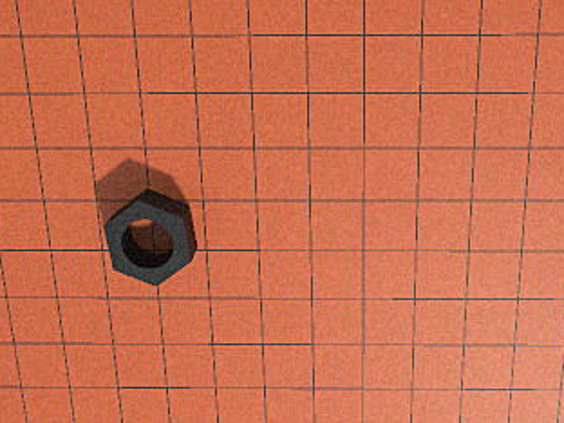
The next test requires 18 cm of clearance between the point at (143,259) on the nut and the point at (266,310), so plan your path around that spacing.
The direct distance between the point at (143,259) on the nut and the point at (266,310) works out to 2.8 cm.
